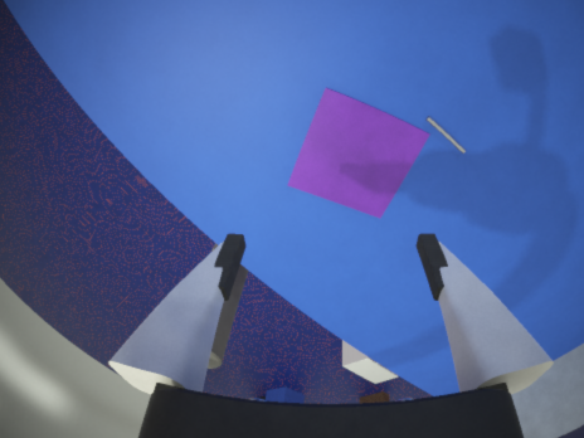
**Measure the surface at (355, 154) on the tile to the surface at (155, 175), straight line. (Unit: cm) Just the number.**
18.1

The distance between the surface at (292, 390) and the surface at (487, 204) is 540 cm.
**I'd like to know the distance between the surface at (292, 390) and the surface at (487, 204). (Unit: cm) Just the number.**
540

